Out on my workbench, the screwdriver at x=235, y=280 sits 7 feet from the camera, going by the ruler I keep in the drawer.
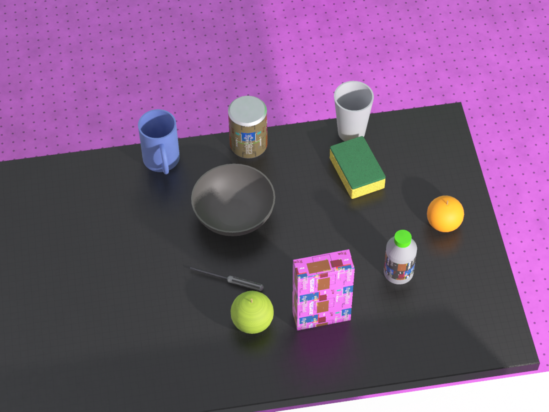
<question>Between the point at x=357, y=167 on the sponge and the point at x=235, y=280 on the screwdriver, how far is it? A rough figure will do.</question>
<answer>I get 1 foot.</answer>
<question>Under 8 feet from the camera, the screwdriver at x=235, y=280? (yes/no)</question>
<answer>yes</answer>
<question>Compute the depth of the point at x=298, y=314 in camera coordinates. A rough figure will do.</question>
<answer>7 feet.</answer>
